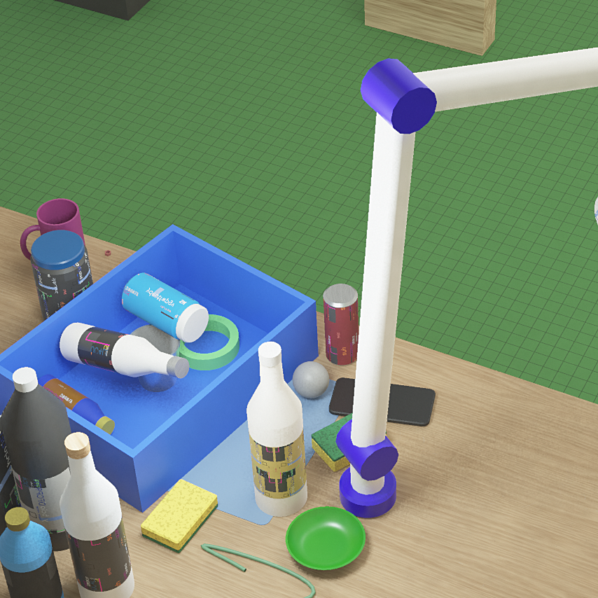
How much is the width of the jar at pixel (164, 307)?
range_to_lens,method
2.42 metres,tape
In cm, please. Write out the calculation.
Distance from the camera = 242.0 cm, as given
Endpoints: (154, 325), (175, 289)
Size in the image = √((175 - 154)² + (325 - 289)²) = 42 px
Focal length ≈ 1590 px
Physical size = distance from the camera × size in the image / focal length = 242.0 × 42 / 1590 = 6.4 cm
